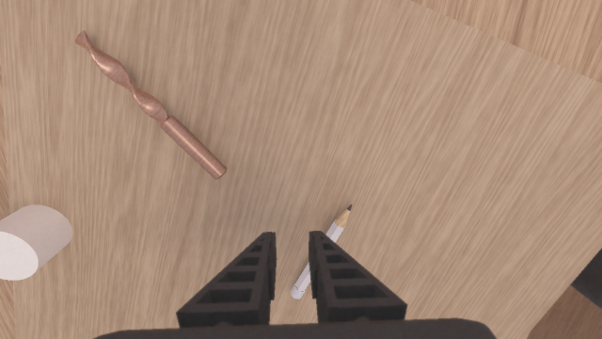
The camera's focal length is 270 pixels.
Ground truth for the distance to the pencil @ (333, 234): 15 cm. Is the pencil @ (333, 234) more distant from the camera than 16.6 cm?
nope
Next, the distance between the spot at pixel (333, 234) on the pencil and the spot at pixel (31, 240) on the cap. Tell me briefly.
14.1 cm
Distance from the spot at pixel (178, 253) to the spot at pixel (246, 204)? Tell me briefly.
I get 5.1 cm.
